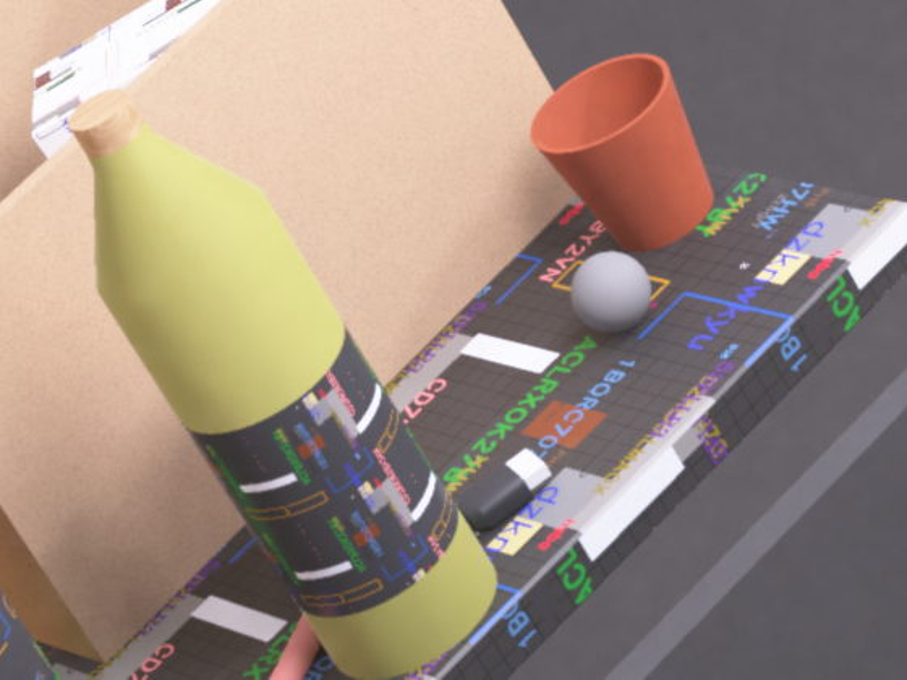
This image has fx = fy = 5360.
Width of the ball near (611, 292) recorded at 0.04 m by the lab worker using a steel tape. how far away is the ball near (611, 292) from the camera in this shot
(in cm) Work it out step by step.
Real span = 4.0 cm, as given
Edges: (572, 292), (650, 292)
Span in pixels = 650 - 572 = 78 px
Depth = focal length · real span / span in pixels = 5360 · 4.0 / 78 = 274.9 cm
